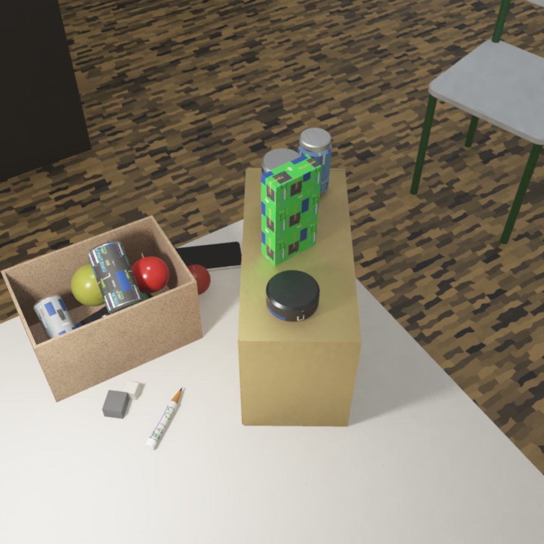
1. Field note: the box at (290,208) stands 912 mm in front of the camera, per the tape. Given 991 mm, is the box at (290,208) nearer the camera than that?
yep
